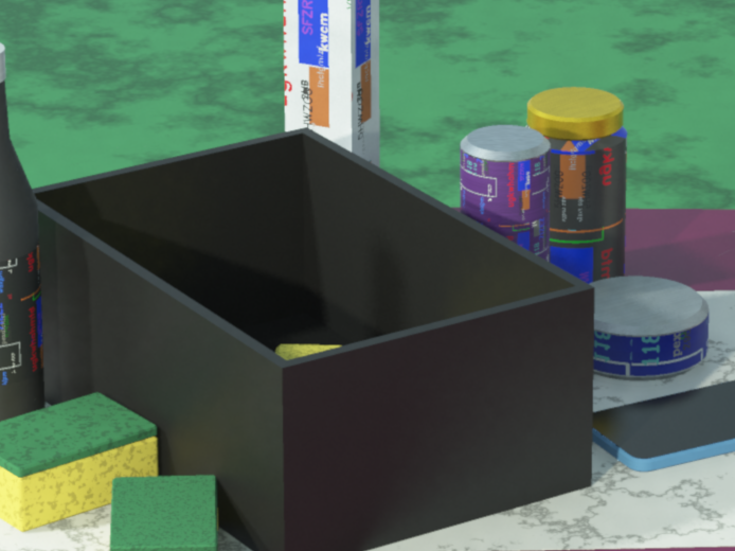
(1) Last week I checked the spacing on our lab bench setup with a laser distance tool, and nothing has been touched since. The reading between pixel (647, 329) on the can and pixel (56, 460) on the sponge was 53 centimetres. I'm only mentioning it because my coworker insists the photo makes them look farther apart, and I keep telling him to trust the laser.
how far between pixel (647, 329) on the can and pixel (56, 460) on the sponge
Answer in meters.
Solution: Straight line: 0.53 m.
